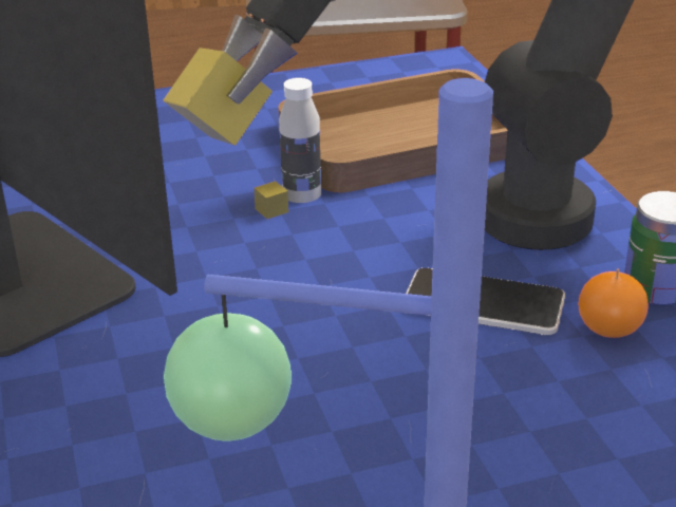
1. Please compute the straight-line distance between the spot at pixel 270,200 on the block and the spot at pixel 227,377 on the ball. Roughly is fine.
68 cm
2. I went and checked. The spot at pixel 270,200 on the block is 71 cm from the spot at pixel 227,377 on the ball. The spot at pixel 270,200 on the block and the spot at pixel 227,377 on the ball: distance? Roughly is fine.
71 cm
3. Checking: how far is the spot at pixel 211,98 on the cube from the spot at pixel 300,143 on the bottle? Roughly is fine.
25 cm
